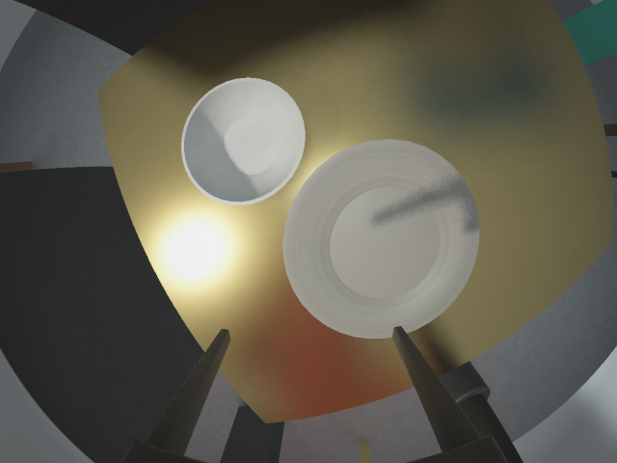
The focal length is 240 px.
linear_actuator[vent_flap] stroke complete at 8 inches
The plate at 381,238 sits 9 inches from the camera.
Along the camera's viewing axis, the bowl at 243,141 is 9 inches out.
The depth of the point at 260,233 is 9 inches.
